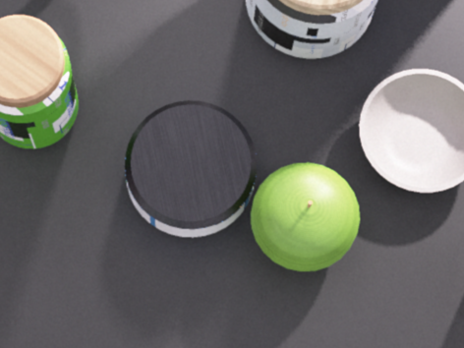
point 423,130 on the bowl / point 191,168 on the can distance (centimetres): 16.1
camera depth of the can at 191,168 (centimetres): 96.2
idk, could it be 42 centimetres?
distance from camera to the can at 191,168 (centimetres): 96.2
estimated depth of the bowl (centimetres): 100.3
